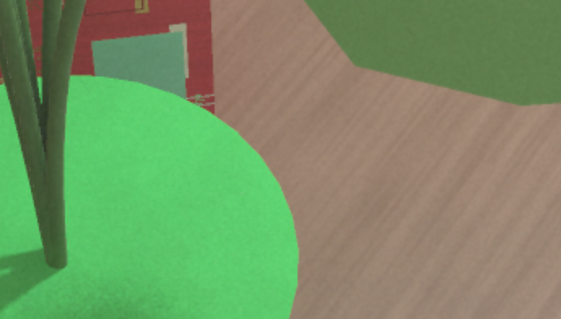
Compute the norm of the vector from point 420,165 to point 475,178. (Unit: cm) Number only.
1.8
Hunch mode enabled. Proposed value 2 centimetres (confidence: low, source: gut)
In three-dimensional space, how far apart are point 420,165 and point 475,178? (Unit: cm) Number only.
1.8
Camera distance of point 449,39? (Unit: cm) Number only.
25.2
